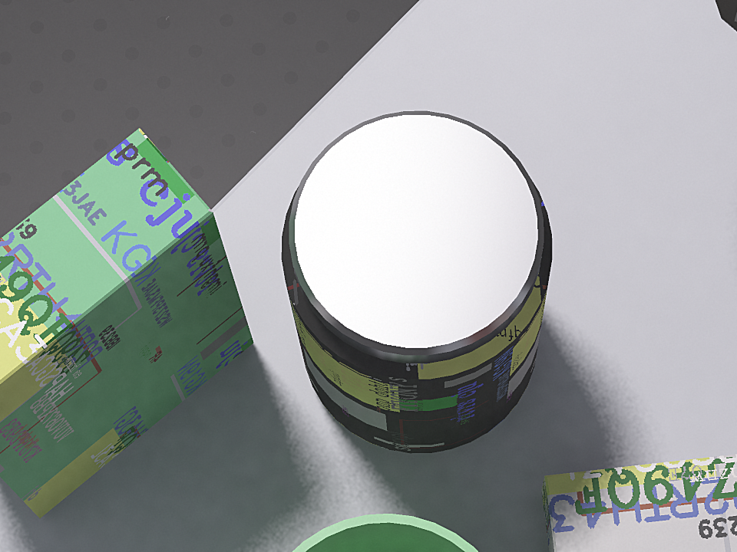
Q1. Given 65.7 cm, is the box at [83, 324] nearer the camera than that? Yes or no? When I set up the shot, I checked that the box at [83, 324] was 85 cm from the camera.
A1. No.

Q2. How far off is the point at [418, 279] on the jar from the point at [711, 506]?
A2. It comes to 18.6 cm.

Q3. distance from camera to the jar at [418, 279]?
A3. The depth is 86.9 cm.

